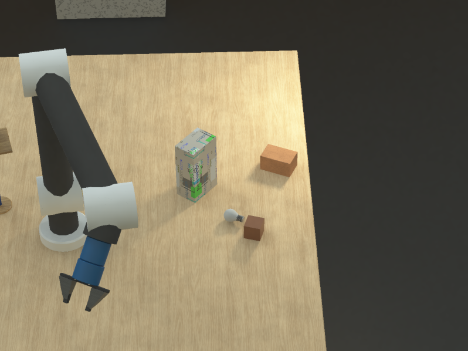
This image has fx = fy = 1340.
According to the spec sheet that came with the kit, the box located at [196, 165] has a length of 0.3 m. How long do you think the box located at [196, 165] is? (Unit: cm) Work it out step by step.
Real span = 30.0 cm, as given
Answer: 30.0 cm
